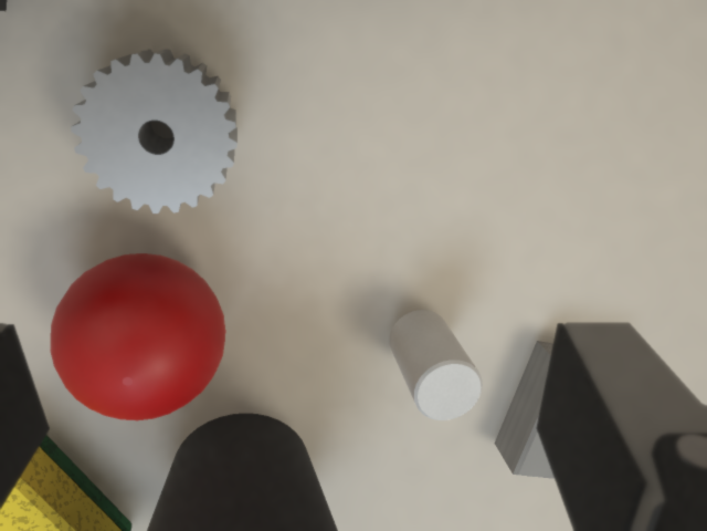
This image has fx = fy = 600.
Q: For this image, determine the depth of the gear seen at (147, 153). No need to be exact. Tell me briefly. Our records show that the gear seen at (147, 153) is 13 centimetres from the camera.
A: That's 13 centimetres.
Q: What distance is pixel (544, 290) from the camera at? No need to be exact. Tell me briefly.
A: That's 18 centimetres.
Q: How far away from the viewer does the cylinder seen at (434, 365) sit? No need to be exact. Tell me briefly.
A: Depth: 15 centimetres.
